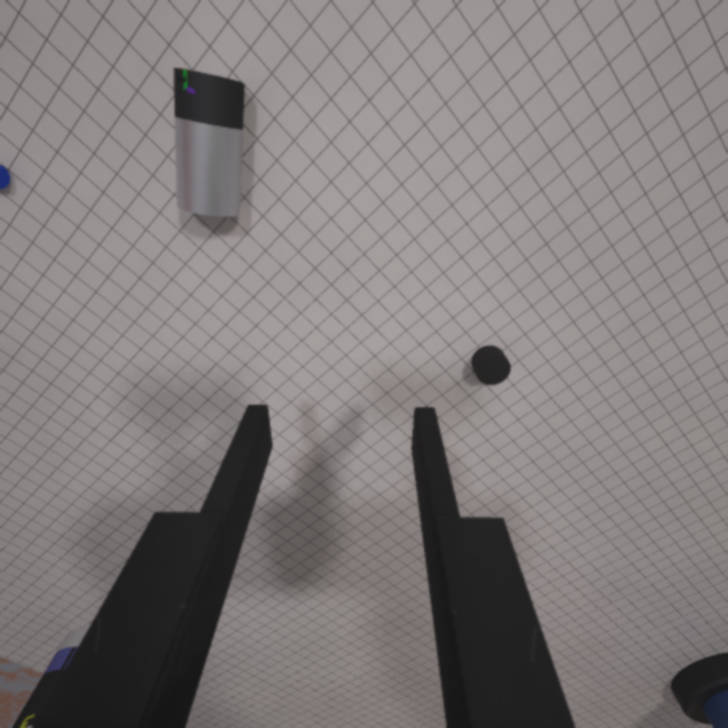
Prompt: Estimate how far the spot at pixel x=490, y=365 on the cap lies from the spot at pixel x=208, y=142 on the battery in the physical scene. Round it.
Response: Straight line: 0.17 metres.

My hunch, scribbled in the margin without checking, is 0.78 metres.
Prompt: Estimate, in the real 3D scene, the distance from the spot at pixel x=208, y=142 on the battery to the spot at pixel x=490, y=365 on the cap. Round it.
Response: My estimate is 0.17 metres.

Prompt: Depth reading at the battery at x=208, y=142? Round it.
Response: 0.16 metres from the camera.

